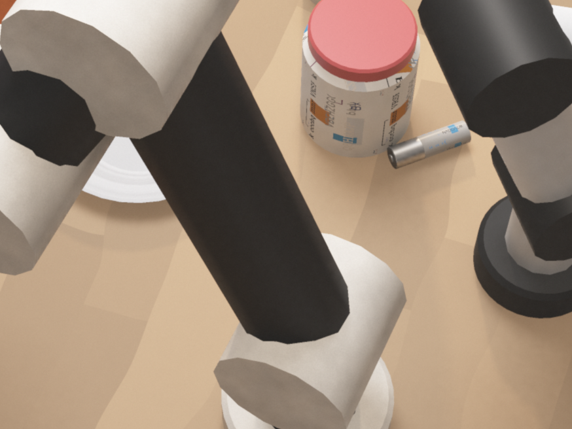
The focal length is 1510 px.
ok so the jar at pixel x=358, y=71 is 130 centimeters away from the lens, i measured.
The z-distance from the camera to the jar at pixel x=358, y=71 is 130 centimeters.
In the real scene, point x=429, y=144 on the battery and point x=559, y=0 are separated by 23.8 centimeters, point to point.
